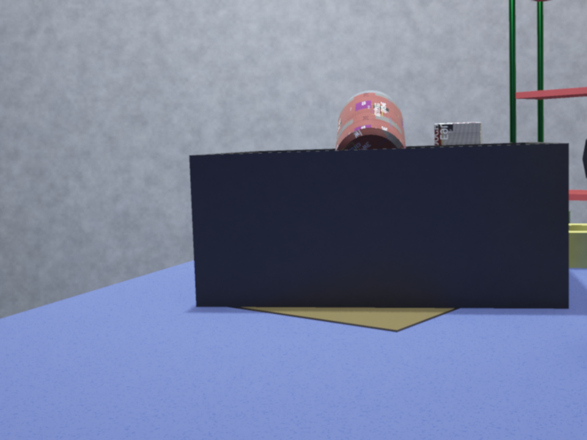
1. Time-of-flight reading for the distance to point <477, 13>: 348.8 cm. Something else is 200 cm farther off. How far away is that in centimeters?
548.8 cm
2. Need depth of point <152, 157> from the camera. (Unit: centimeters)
354.6 cm
